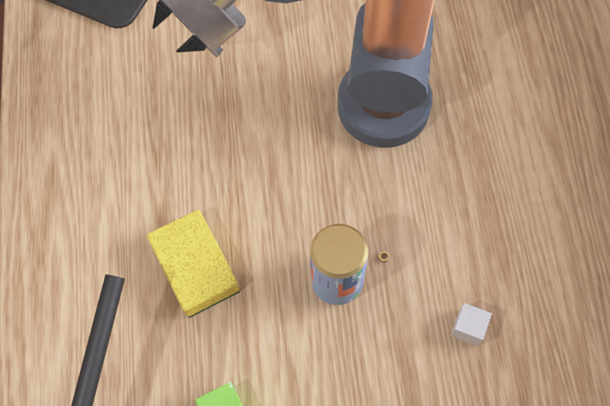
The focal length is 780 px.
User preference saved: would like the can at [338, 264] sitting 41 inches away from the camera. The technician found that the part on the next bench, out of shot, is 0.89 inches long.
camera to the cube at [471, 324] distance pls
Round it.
37 inches
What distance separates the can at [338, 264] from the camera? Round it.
35 inches
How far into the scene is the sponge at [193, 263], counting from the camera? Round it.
38 inches
